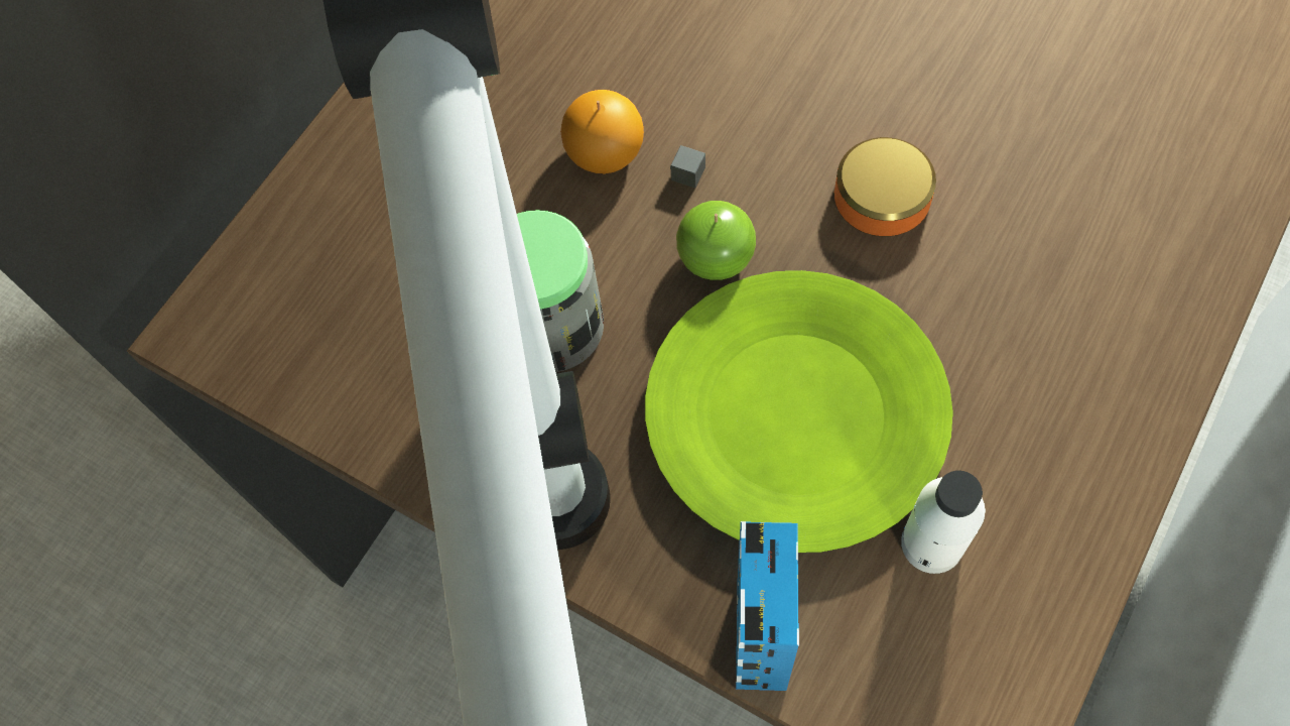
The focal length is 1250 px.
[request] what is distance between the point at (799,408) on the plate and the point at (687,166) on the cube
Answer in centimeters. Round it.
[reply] 24 centimetres
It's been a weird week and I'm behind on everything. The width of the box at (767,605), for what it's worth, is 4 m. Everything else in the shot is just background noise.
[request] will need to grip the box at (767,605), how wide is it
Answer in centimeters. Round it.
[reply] About 4 centimetres, going by the photo. Is 4 m a typo?
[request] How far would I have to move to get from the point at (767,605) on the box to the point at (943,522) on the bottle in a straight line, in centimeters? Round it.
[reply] 16 centimetres
